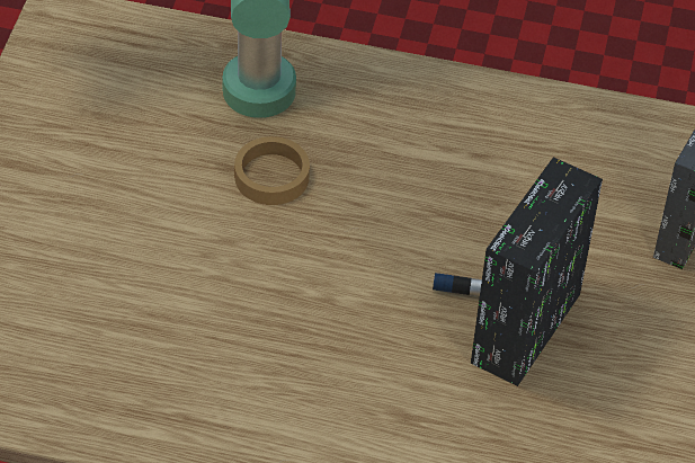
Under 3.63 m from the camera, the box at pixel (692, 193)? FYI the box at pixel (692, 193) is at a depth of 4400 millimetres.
no
